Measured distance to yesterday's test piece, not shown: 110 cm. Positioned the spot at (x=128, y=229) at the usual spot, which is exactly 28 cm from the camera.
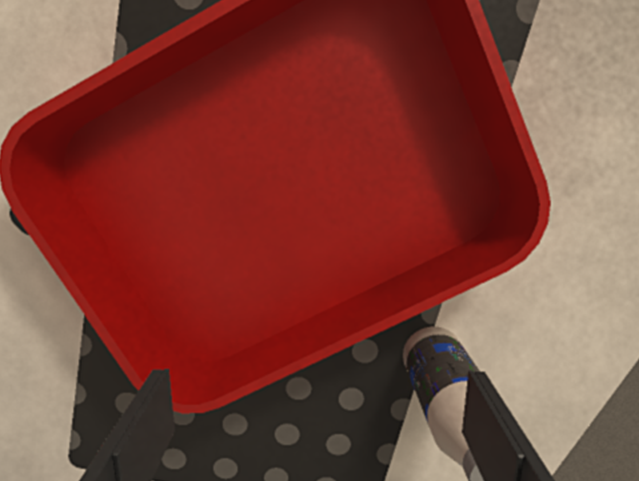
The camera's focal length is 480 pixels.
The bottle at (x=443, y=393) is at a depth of 23 cm.
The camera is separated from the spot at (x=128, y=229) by 28 cm.
